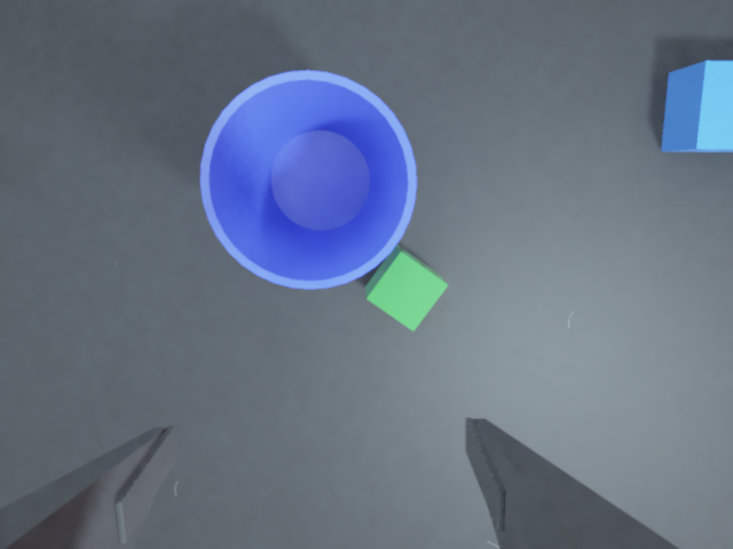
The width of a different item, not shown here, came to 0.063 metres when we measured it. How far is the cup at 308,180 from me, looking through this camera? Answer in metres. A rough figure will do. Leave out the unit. 0.27
